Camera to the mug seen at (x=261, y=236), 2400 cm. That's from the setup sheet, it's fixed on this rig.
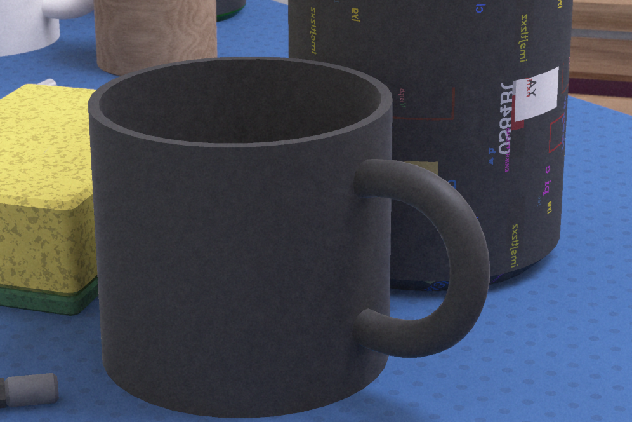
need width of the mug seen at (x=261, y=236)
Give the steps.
2400 cm can't be right, so I'll go by the picture.
Depth ≈ 41.0 cm
Opposite edges: (95, 245), (479, 223)
Span in the image = sqrt((479 - 95)^2 + (245 - 223)^2) = 385 px
Focal length ≈ 1590 px
True span = depth * span in the image / focal length = 41.0 * 385 / 1590 = 9.9 cm
